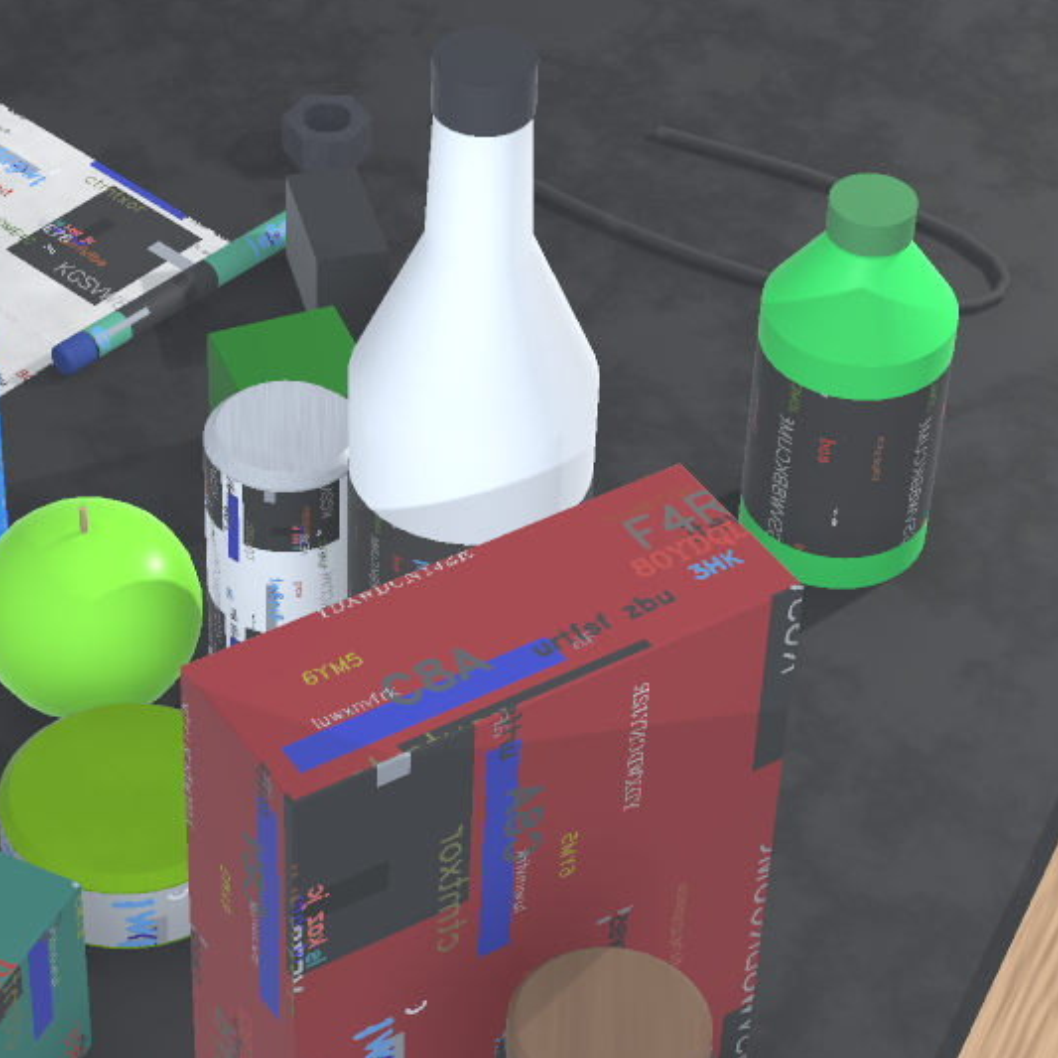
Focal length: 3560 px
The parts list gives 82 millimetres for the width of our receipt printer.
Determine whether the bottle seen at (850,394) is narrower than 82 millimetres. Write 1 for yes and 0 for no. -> 1
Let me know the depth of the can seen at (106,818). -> 1145 millimetres
